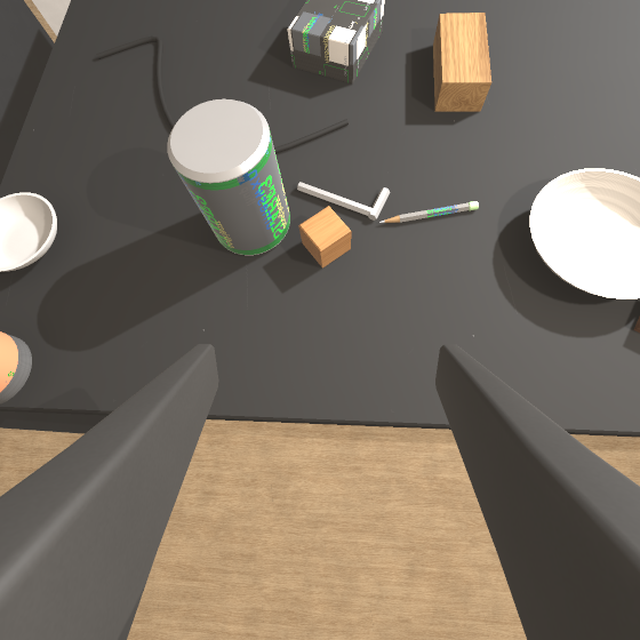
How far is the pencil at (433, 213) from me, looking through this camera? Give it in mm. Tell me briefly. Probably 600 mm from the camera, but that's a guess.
Along the camera's viewing axis, the pencil at (433, 213) is 352 mm out.

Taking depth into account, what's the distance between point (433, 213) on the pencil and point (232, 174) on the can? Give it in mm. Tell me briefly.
Between point (433, 213) on the pencil and point (232, 174) on the can, the distance is 190 mm.

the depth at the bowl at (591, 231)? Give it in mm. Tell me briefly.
Measured from the camera, the bowl at (591, 231) is 338 mm away.

